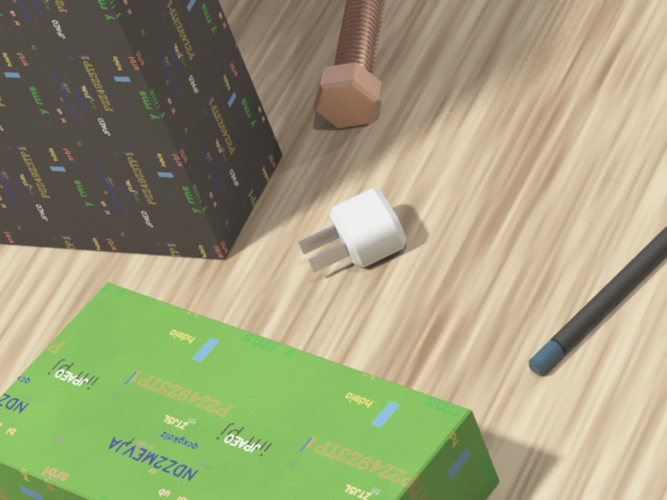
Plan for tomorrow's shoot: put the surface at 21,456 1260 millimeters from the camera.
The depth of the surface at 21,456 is 1071 millimeters.
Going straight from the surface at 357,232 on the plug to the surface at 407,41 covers 138 millimeters.
